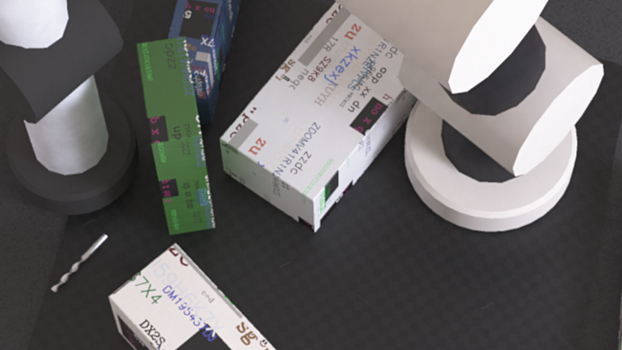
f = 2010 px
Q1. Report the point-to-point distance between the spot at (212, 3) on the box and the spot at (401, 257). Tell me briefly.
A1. Roughly 0.26 m in a straight line.

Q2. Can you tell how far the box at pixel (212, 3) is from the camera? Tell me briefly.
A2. 1.67 m or so.

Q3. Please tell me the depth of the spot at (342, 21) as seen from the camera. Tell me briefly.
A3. Roughly 1.69 m from the viewpoint.

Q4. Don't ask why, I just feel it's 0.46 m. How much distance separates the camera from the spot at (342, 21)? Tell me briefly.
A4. It's about 1.69 m away.

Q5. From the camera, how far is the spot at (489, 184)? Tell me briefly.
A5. It's about 1.66 m away.

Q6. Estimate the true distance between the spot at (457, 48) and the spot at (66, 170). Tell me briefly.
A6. Somewhere around 0.52 m.

